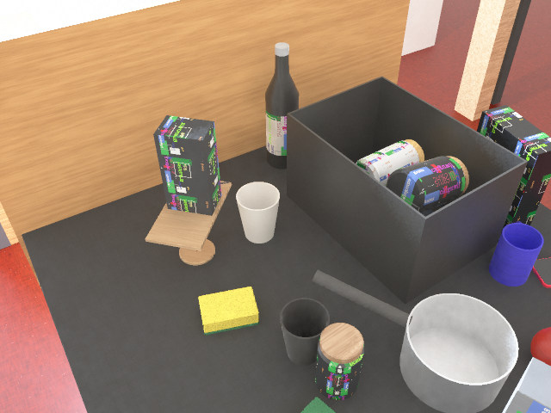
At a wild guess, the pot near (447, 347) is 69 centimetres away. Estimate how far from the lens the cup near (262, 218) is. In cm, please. 108.8
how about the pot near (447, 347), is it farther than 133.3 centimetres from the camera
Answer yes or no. No
